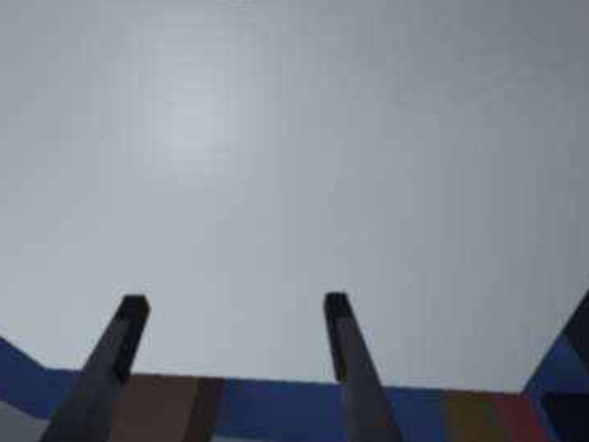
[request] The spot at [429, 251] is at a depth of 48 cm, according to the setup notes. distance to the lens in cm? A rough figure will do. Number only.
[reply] 48
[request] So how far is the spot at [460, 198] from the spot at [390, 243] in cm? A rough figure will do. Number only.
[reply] 11
